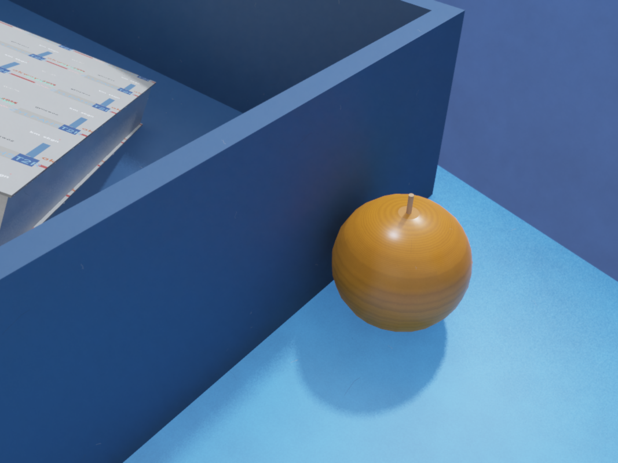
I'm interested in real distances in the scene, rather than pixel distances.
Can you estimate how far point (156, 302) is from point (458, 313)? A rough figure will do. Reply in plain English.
About 16 centimetres.
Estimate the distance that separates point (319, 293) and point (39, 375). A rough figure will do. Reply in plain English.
My estimate is 16 centimetres.
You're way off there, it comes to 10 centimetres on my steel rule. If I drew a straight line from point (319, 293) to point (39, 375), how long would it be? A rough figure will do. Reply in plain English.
That's given as 10 centimetres.
